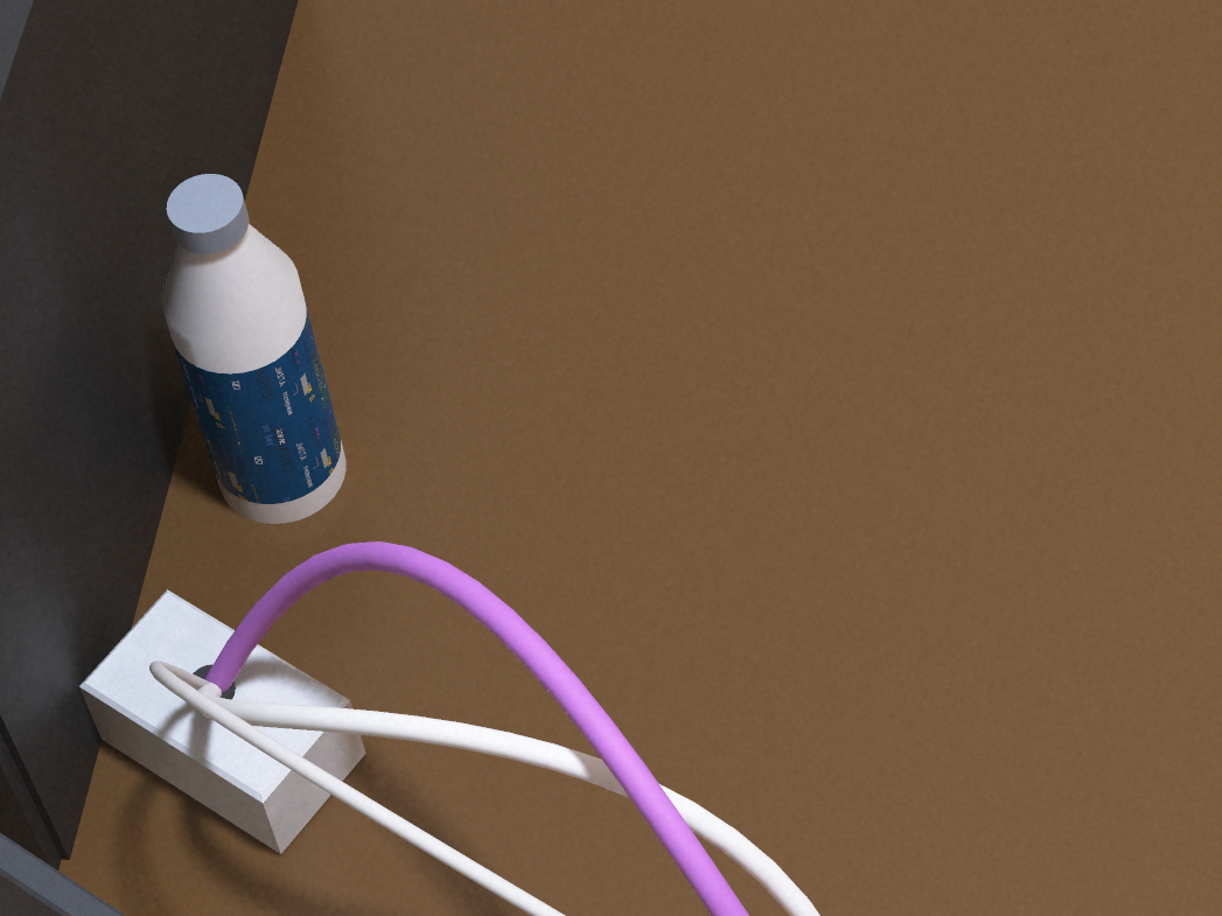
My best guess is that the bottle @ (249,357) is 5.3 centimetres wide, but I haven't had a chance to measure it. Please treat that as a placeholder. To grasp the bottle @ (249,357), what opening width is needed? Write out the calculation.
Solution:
Depth ≈ 119.2 cm
Edge pixels: (181, 365), (312, 330)
Span in the image = √((312 − 181)² + (365 − 330)²) = 136 px
Focal length ≈ 2960 px
Physical span = depth × span in the image ÷ focal length = 119.2 × 136 ÷ 2960 = 5.5 cm
